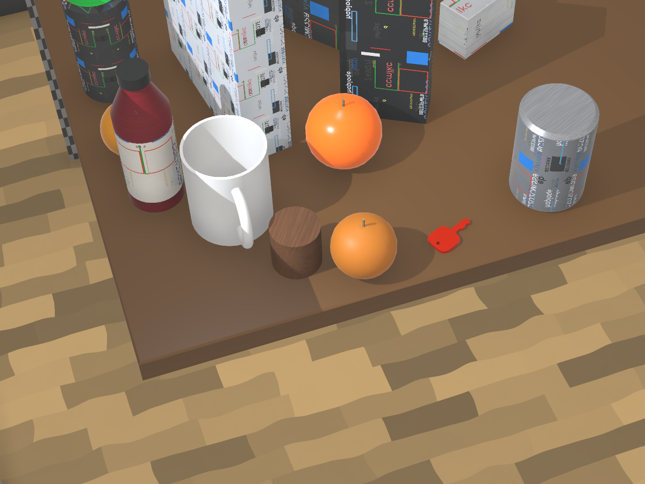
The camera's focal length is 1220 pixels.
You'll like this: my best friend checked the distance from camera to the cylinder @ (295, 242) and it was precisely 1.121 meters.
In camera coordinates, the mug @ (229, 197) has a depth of 1.127 meters.
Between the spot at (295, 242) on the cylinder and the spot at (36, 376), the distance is 1.165 meters.
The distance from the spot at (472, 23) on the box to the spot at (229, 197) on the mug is 0.357 meters.
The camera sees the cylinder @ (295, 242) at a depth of 1.121 meters.
